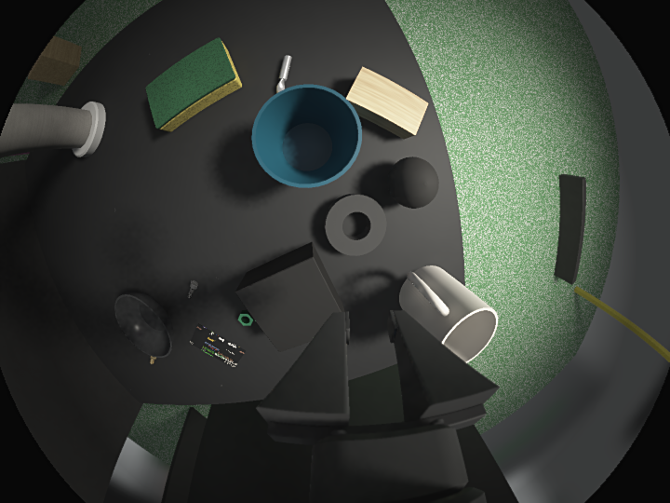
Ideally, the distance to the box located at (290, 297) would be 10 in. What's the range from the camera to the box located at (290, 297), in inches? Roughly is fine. approximately 9 in
